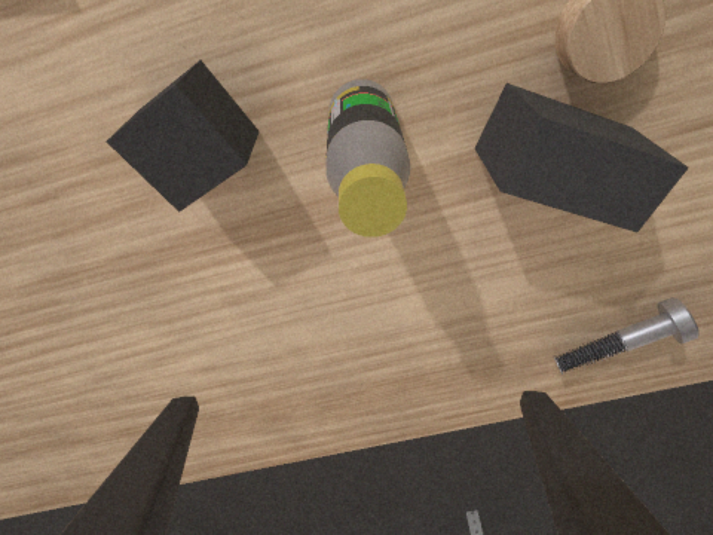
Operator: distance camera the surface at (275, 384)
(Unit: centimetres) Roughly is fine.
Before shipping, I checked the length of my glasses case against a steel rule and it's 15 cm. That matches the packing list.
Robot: 46 cm
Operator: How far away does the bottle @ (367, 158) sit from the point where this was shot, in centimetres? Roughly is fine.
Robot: 21 cm
